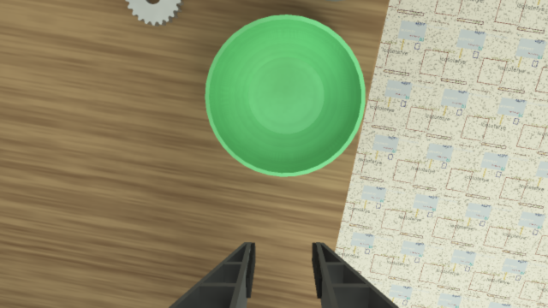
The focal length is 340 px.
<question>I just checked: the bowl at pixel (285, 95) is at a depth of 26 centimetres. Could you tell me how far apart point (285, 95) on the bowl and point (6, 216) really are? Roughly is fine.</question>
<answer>27 centimetres</answer>
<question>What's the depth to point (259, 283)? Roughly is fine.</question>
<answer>30 centimetres</answer>
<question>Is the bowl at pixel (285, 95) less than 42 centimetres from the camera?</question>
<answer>yes</answer>
